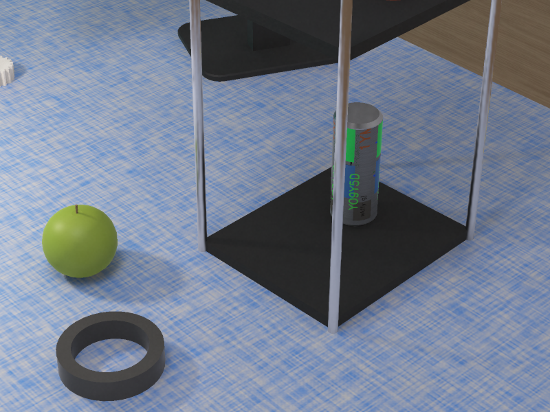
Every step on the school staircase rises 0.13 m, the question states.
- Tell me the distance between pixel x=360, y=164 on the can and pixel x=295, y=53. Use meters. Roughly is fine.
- Around 0.4 m, point to point.
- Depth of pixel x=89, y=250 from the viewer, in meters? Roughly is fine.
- Roughly 1.3 m from the viewpoint.
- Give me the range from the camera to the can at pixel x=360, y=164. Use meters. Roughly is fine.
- Estimated at 1.4 m.
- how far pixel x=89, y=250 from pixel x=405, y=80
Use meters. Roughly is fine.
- Somewhere around 0.6 m.
